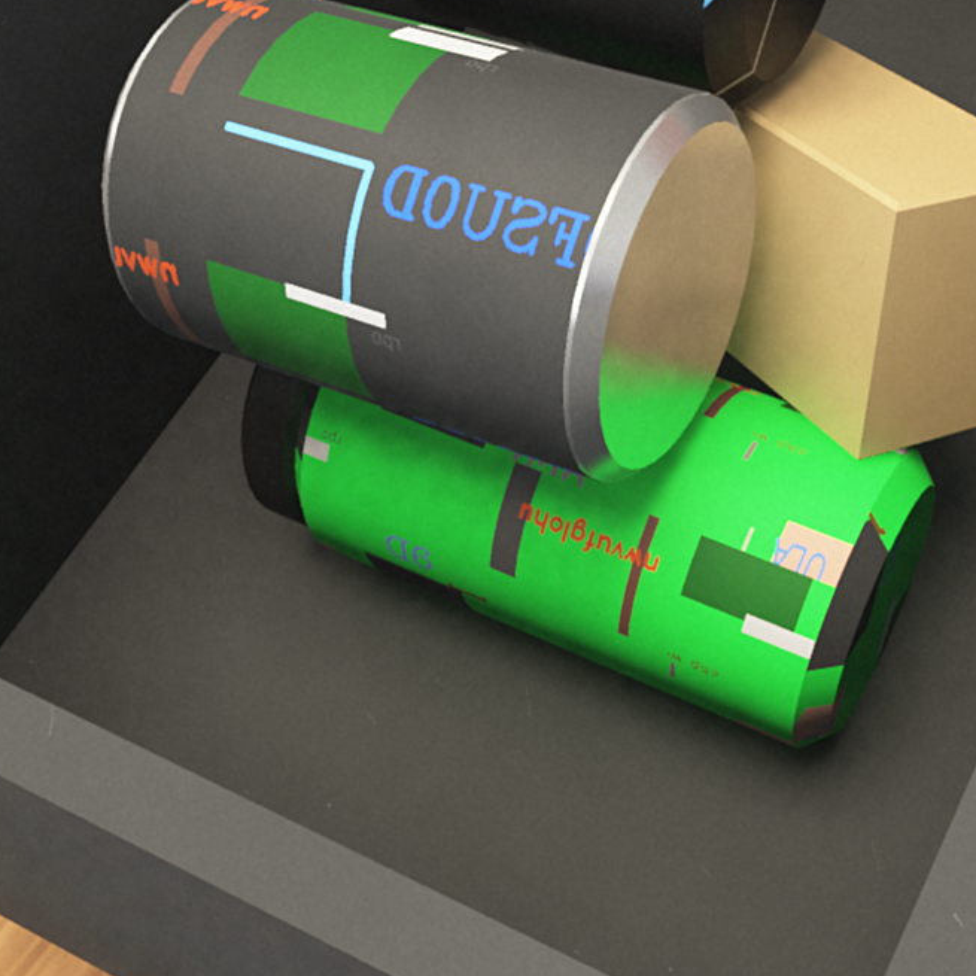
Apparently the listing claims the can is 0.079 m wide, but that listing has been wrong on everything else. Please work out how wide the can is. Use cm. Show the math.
Distance from the camera ≈ 30.9 cm
Edges: (379, 406), (468, 35)
Apparent size = √((468 − 379)² + (406 − 35)²) = 382 px
Focal length ≈ 1640 px
Actual size = distance from the camera × apparent size / focal length = 30.9 × 382 / 1640 = 7.2 cm
